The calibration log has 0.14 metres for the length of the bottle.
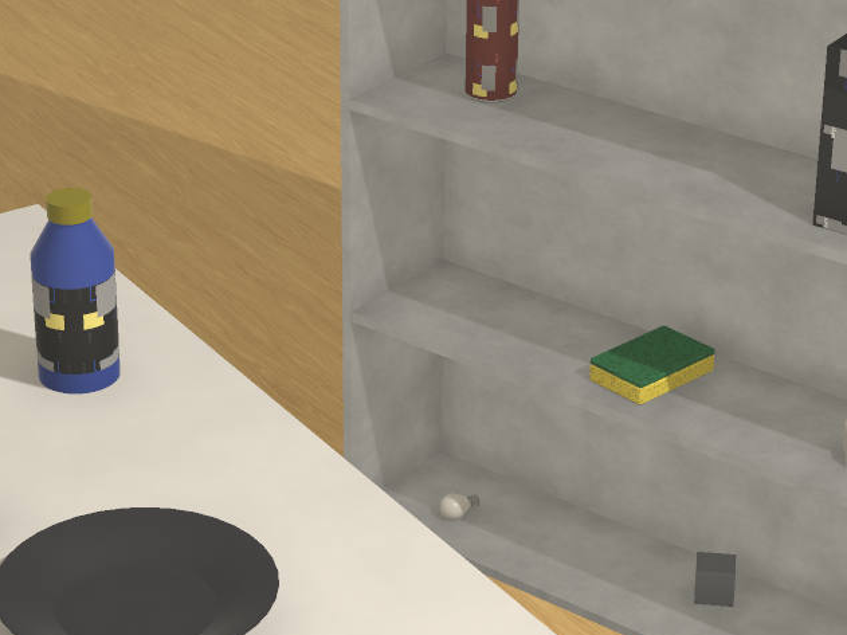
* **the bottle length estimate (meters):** 0.14
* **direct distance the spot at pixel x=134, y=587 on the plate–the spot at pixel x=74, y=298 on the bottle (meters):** 0.25
